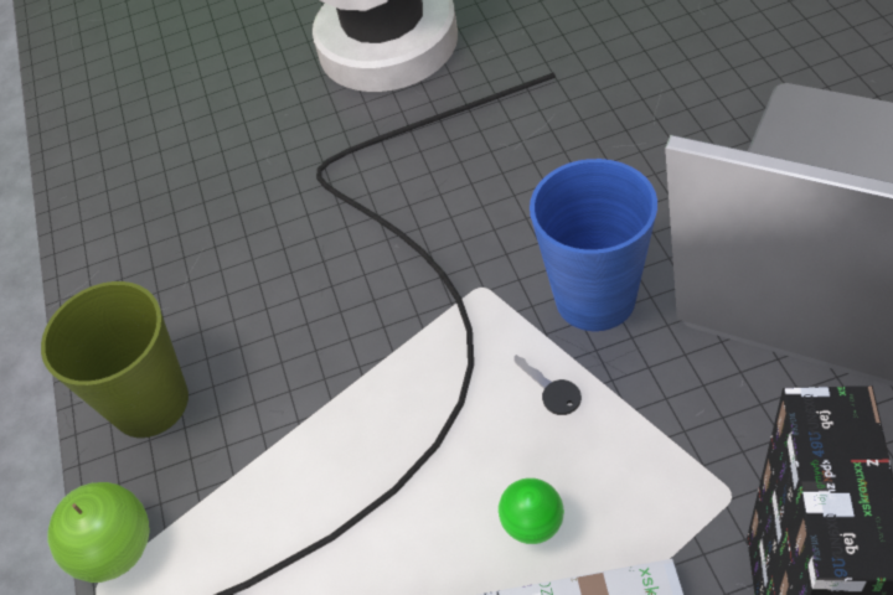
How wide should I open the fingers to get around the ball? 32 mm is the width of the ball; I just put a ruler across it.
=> 32 mm wide.
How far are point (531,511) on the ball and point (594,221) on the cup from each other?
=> 178 mm
